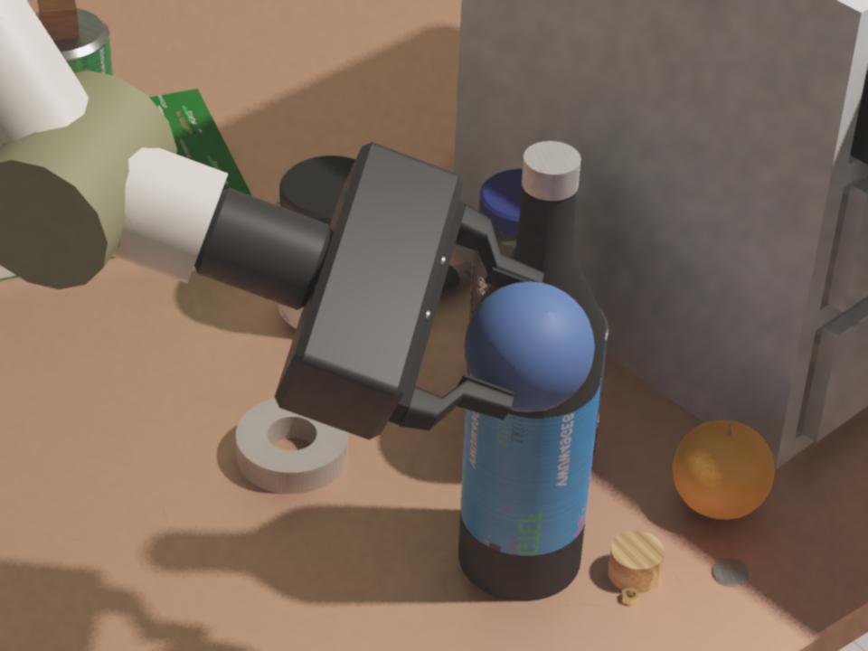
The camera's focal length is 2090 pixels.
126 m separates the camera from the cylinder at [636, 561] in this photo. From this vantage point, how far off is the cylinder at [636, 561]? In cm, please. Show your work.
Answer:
126 m can't be right, so I'll go by the picture.
Physical span ~ 3.2 cm
Edges: (609, 557), (662, 565)
Span in the image = sqrt((662 - 609)**2 + (565 - 557)**2) = 54 px
Distance = focal length * physical span / span in the image = 2090 * 3.2 / 54 = 123.9 cm
